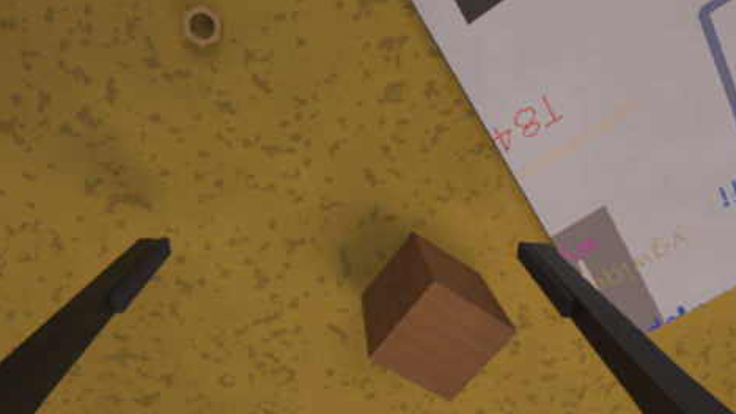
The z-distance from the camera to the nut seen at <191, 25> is 110 mm.
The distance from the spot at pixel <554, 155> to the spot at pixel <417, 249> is 54 mm.
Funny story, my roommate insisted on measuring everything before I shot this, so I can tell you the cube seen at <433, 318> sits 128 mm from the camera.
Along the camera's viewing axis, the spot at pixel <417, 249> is 142 mm out.
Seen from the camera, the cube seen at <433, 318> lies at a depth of 128 mm.
